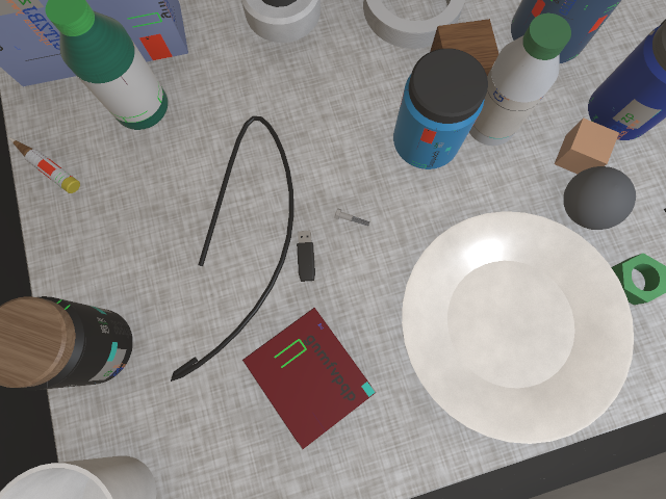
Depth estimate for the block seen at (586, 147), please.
43 centimeters

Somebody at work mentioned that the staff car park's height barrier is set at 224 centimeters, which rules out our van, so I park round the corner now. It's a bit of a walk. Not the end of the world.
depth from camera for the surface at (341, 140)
47 centimeters

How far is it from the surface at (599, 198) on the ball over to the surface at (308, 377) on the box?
29 centimeters

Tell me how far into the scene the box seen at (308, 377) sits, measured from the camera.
39 centimeters

